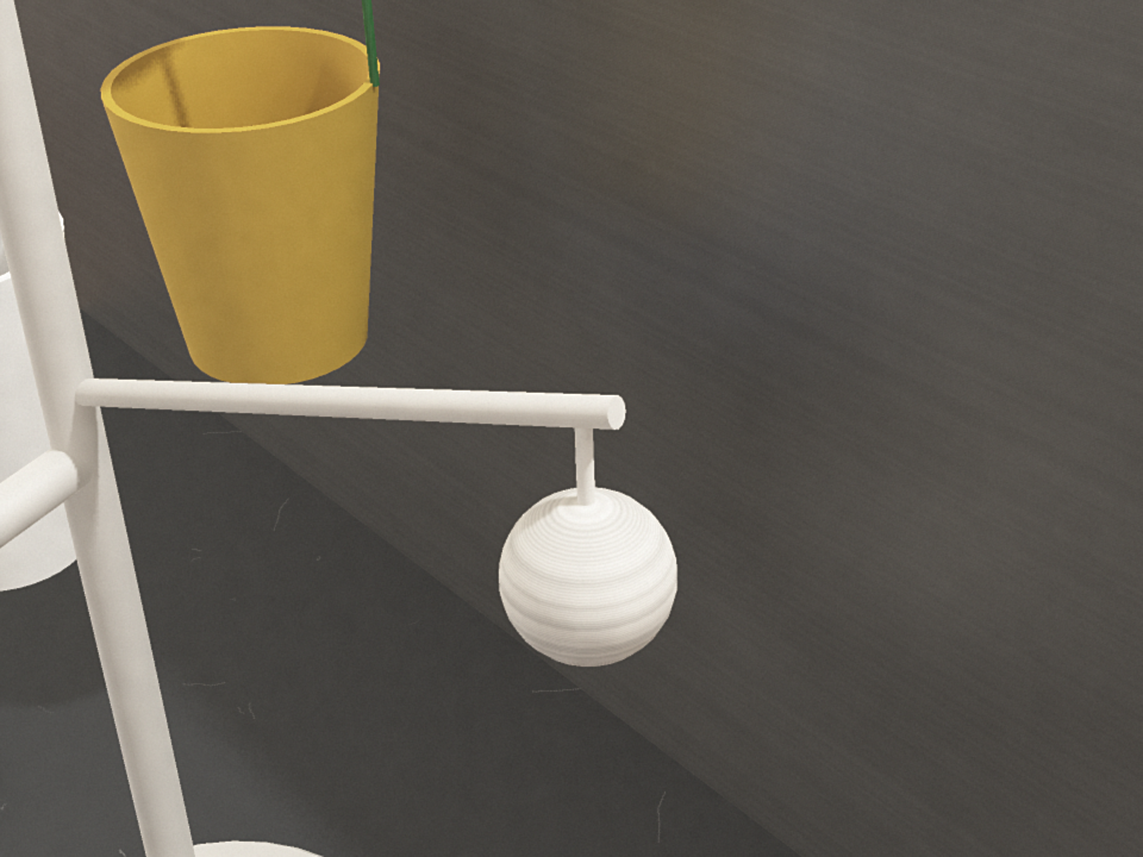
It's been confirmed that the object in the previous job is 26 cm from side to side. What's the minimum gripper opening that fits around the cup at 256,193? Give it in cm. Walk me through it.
Depth ≈ 55.6 cm
Endpoints: (150, 240), (374, 165)
Span in pixels = sqrt((374 - 150)^2 + (240 - 165)^2) = 236 px
Focal length ≈ 1760 px
Actual span = depth * span in pixels / focal length = 55.6 * 236 / 1760 = 7.5 cm
